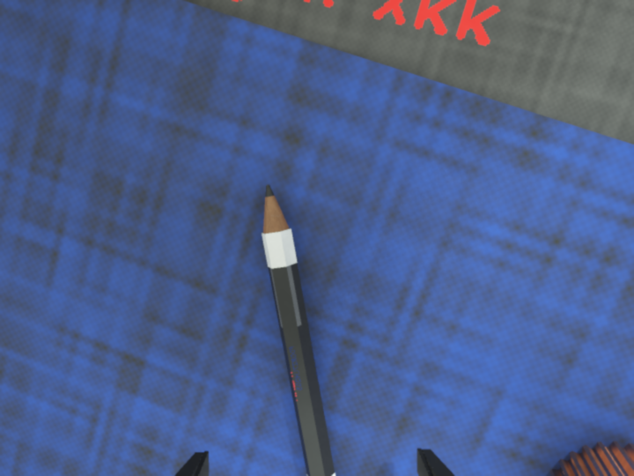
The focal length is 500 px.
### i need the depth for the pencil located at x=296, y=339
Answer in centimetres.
Roughly 14.9 cm from the viewpoint.

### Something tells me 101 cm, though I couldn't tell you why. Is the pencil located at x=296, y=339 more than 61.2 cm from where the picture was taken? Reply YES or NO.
NO

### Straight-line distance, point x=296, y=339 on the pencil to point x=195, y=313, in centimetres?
3.7 cm

